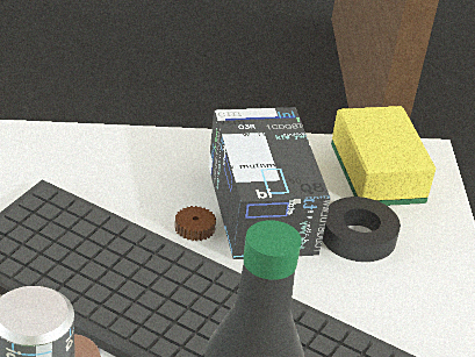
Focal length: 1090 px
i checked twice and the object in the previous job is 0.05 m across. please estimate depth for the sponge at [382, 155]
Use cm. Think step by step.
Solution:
Real span ≈ 8.2 cm
Edge pixels: (338, 158), (427, 154)
Apparent span = √((427 - 338)² + (158 - 154)²) = 89 px
Depth = focal length × real span / apparent span = 1090 × 8.2 / 89 = 100.4 cm
